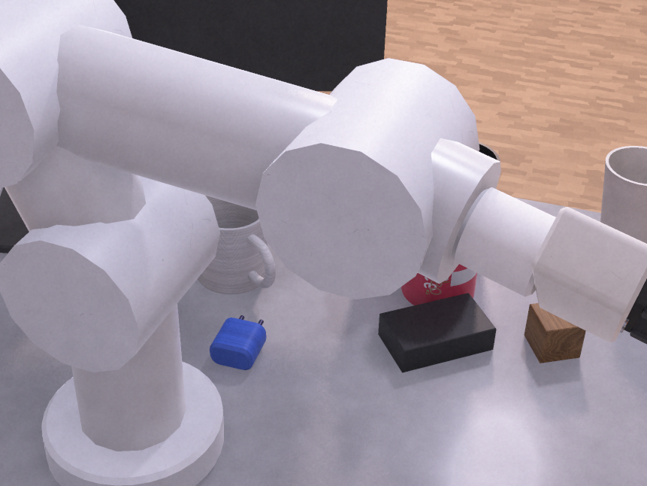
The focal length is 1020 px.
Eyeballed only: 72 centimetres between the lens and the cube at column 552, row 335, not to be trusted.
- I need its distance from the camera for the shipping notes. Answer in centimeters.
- 91.5 centimetres
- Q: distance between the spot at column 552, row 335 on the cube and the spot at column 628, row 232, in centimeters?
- 17.8 centimetres
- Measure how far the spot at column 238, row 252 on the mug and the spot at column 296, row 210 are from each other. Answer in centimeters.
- 36.3 centimetres
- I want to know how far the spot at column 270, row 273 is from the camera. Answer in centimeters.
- 95.9 centimetres
